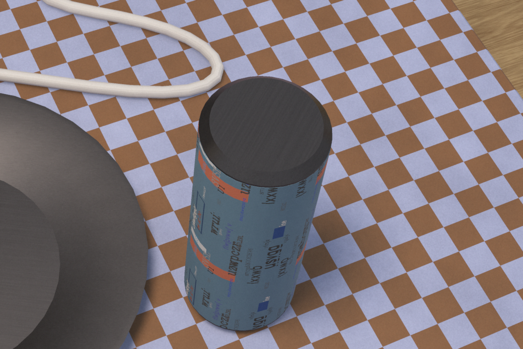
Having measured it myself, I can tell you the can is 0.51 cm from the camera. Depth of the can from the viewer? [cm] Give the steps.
0.51 cm can't be right, so I'll go by the picture.
Real span ≈ 5.2 cm
Opposite edges: (192, 188), (312, 218)
Span in the image = √((312 - 192)² + (218 - 188)²) = 124 px
Focal length ≈ 1220 px
Depth = focal length · real span / span in the image = 1220 · 5.2 / 124 = 51.2 cm
